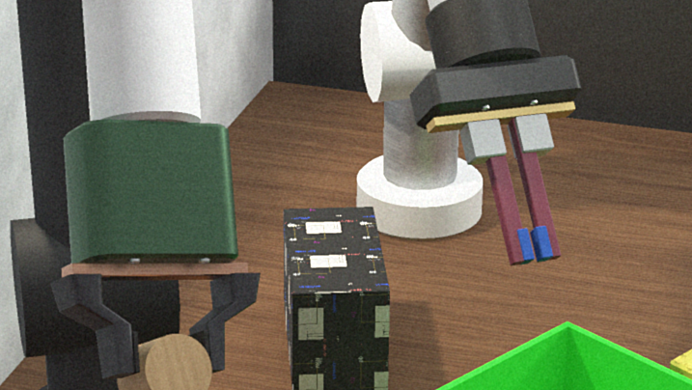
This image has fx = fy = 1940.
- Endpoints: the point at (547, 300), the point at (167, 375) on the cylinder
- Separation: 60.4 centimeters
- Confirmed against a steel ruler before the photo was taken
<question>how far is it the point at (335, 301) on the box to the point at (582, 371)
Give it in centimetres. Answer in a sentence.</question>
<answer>Measured in 3D, the distance from the point at (335, 301) on the box to the point at (582, 371) is 16.6 centimeters.</answer>
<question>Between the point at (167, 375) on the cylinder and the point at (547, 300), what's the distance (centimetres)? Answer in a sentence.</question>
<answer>The point at (167, 375) on the cylinder and the point at (547, 300) are 60.4 centimeters apart.</answer>
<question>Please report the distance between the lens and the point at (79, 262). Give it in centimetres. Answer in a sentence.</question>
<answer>Along the camera's viewing axis, the point at (79, 262) is 86.1 centimeters out.</answer>
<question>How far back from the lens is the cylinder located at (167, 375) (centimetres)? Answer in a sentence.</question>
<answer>Seen from the camera, the cylinder located at (167, 375) lies at a depth of 85.1 centimeters.</answer>
